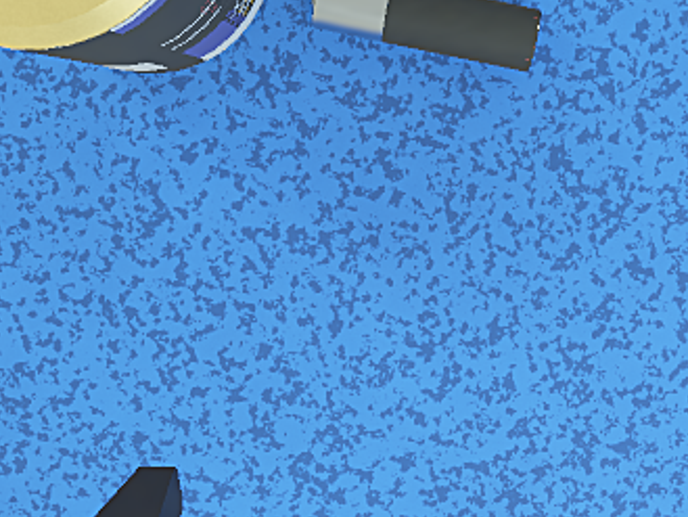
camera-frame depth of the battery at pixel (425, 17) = 30.9 cm
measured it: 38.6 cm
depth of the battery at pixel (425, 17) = 38.6 cm
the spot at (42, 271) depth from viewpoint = 43.2 cm
